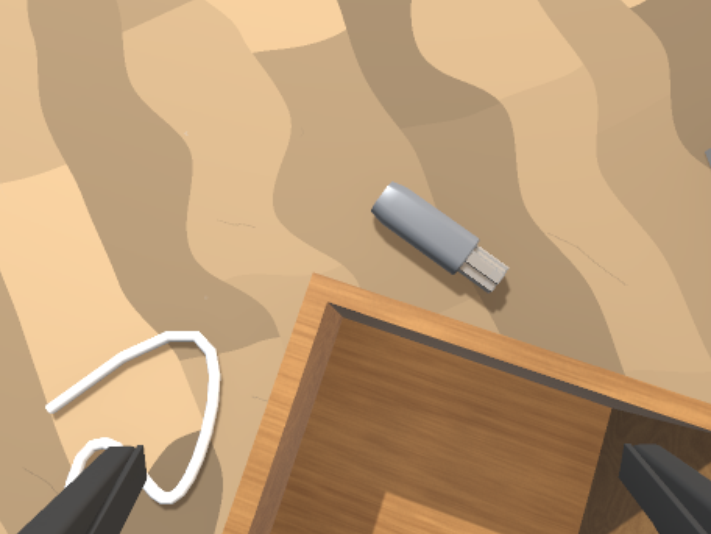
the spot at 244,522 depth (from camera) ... 14 cm
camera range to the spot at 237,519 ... 14 cm
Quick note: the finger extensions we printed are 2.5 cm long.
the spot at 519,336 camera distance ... 22 cm
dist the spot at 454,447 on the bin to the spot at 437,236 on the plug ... 8 cm
